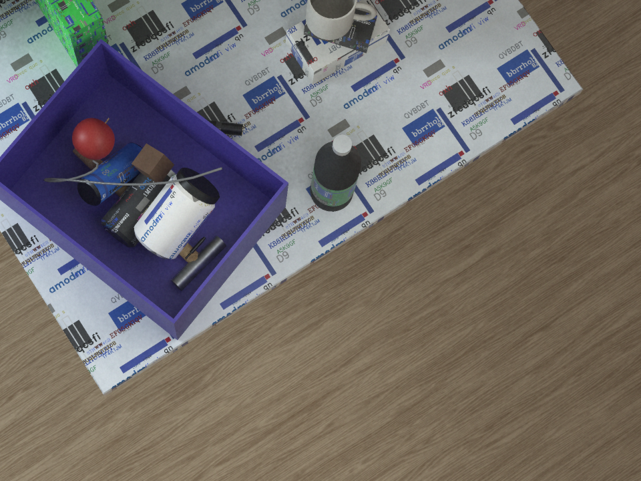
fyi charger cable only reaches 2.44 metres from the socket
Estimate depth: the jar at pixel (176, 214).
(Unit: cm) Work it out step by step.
Actual size ≈ 15.3 cm
Edges: (149, 249), (204, 177)
Apparent size = √((204 - 149)² + (249 - 177)²) = 91 px
Focal length ≈ 1700 px
Depth = focal length × actual size / apparent size = 1700 × 15.3 / 91 = 285.8 cm
